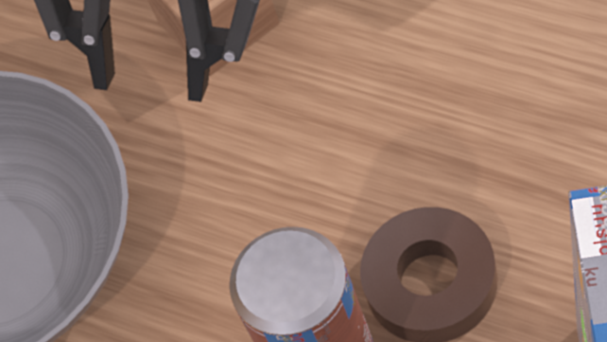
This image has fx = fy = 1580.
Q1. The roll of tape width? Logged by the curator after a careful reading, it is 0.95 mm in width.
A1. That 0.95 mm doesn't fit this picture. I'd estimate 70 mm.

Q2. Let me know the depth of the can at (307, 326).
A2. About 695 mm from the camera.

